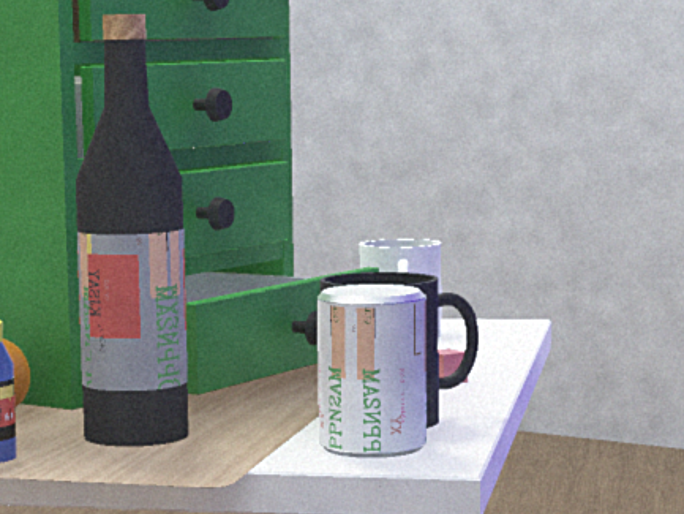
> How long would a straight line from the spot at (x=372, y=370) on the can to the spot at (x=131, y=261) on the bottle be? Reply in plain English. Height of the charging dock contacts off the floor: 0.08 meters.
Between the spot at (x=372, y=370) on the can and the spot at (x=131, y=261) on the bottle, the distance is 0.19 meters.
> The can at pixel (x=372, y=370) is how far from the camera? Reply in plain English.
The can at pixel (x=372, y=370) has a depth from the camera of 1.3 meters.
